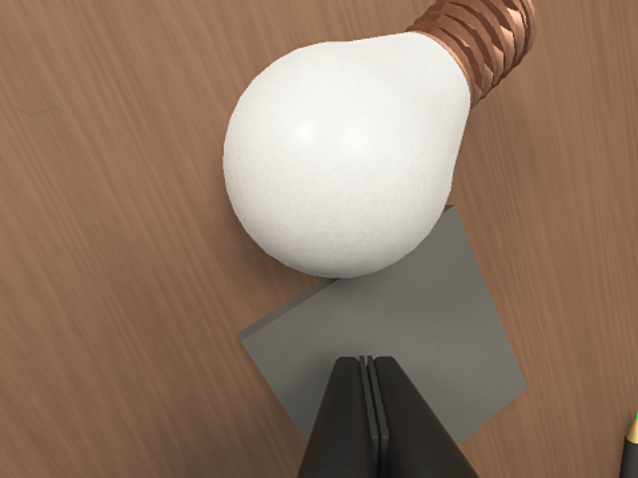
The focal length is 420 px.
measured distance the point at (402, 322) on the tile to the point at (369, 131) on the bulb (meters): 0.076
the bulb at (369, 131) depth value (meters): 0.073
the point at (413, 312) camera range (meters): 0.133
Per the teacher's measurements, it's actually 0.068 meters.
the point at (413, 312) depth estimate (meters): 0.068
